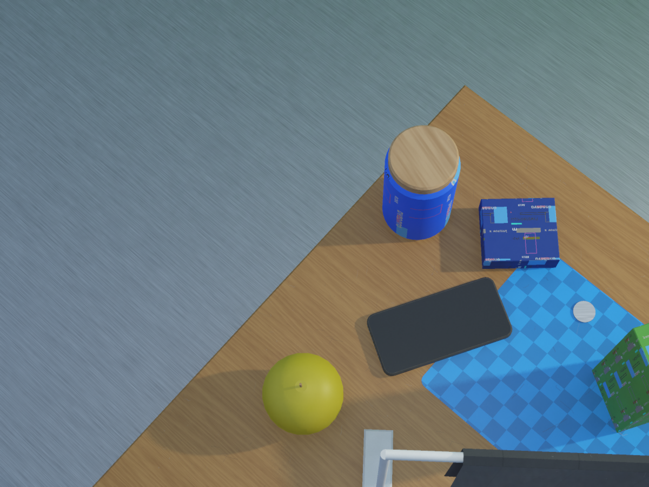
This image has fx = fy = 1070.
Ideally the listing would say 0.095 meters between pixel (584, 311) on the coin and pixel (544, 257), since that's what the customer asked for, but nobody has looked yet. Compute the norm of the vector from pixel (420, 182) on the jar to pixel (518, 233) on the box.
0.164 meters.

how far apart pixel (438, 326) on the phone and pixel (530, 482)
0.398 meters.

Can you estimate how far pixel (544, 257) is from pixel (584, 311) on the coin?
0.073 meters.

